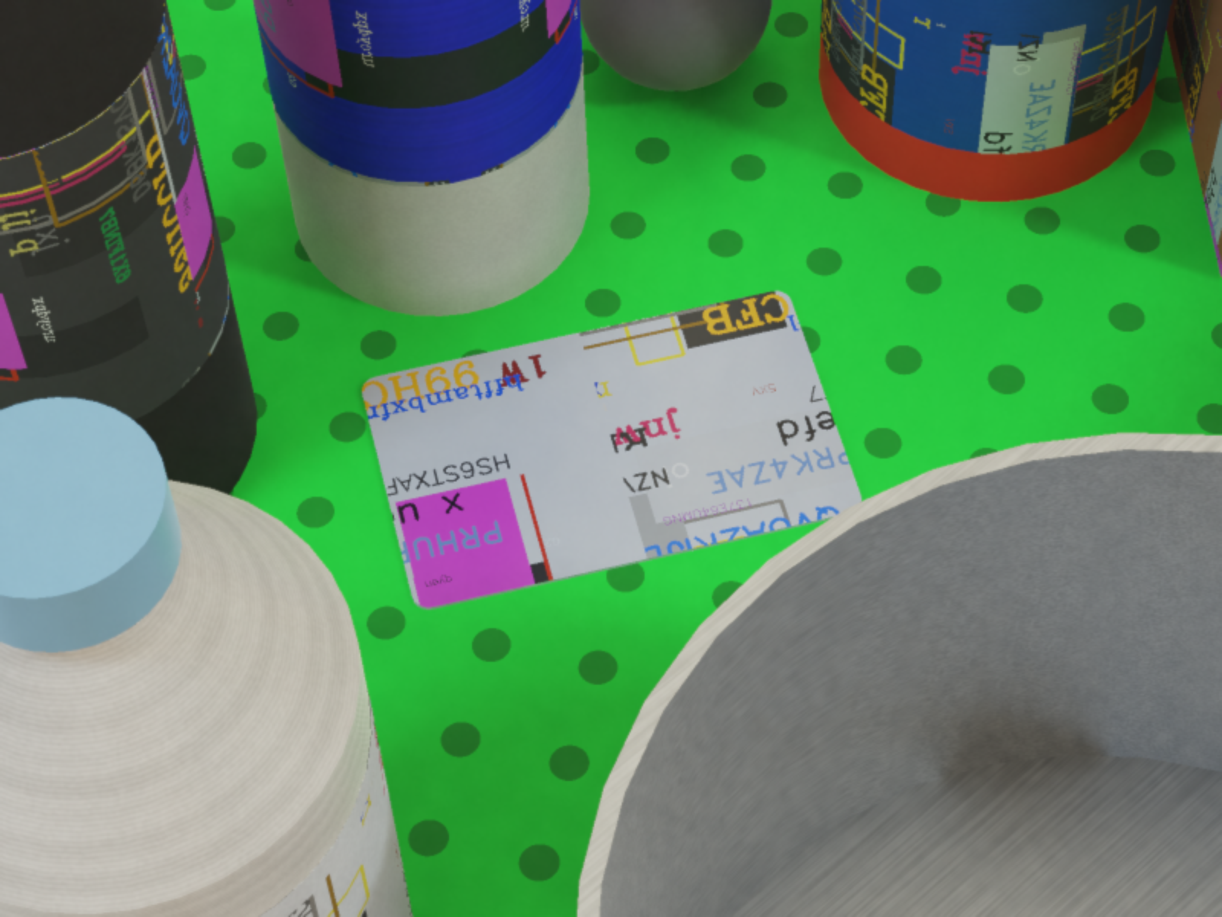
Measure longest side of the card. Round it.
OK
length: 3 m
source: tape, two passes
About 3 inches, going by the photo. Is 3 m a typo?
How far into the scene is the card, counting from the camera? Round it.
22 inches
